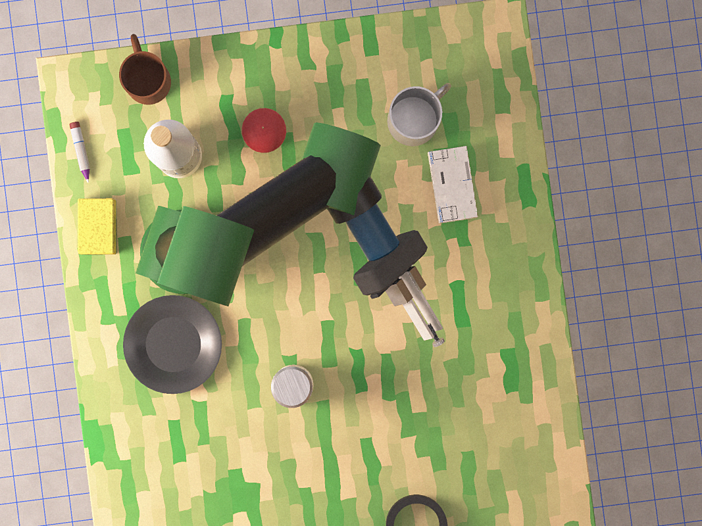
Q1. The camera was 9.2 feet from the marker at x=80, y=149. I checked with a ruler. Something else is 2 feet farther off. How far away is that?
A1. 11.2 feet

